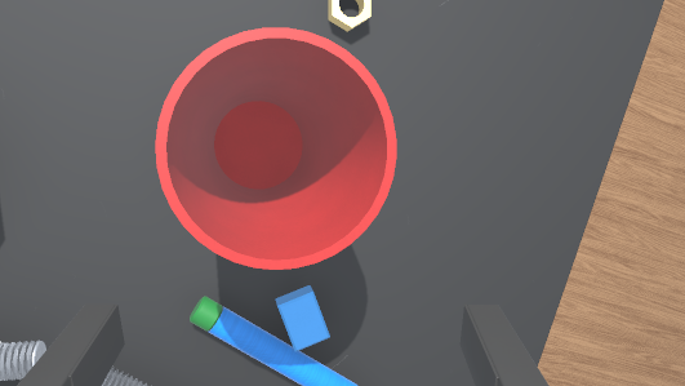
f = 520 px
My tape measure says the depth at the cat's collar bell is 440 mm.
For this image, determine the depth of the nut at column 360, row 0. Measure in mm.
255 mm
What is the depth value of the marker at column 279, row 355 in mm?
257 mm
